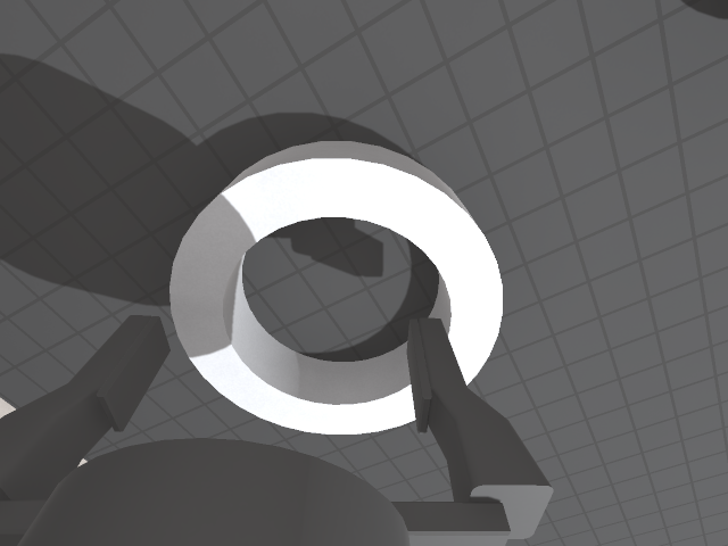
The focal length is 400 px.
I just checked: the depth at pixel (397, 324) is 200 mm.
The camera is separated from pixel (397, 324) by 200 mm.
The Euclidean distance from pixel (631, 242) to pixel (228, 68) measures 183 mm.
